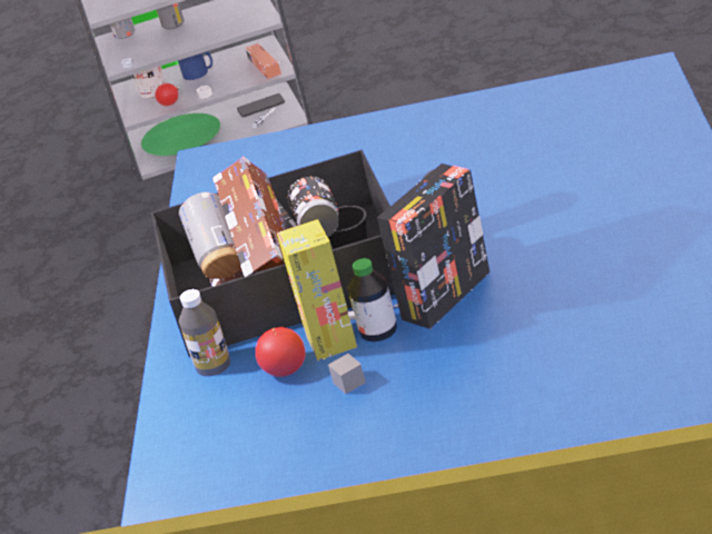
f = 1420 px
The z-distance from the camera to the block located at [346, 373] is 7.2 ft.
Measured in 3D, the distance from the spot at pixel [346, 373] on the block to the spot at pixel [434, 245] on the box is 0.8 ft.
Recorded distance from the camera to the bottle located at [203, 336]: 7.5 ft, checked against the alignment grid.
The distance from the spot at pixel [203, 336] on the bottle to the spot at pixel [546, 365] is 1.8 ft.
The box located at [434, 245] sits 7.4 ft from the camera.
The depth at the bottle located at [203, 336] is 7.5 ft.
